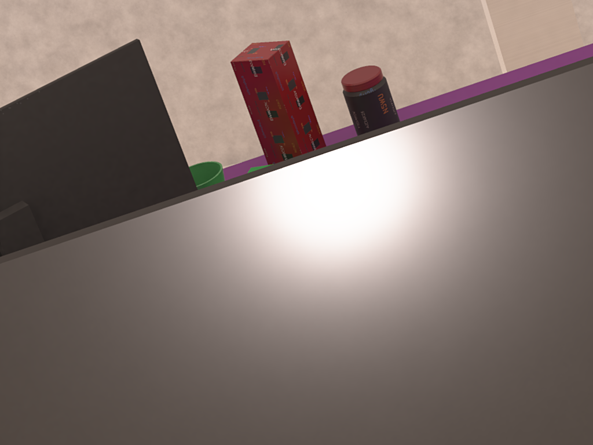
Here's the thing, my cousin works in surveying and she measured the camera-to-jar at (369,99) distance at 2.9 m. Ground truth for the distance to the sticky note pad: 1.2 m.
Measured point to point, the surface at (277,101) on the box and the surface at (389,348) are 0.7 m apart.
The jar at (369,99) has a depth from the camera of 2.9 m.
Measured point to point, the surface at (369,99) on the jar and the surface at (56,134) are 0.6 m apart.
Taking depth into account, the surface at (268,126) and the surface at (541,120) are 0.8 m apart.
